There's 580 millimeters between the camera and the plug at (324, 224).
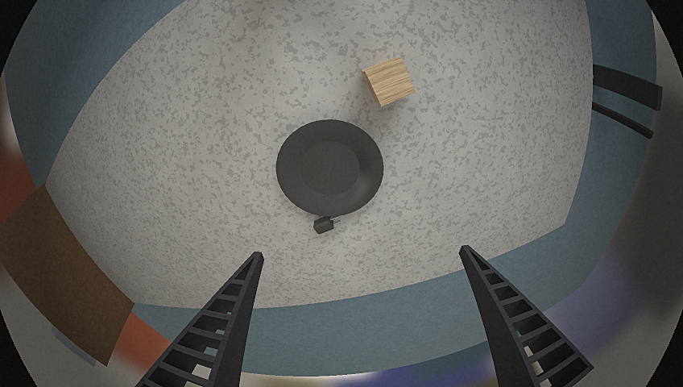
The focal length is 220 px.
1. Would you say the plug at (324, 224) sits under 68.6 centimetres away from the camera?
Yes
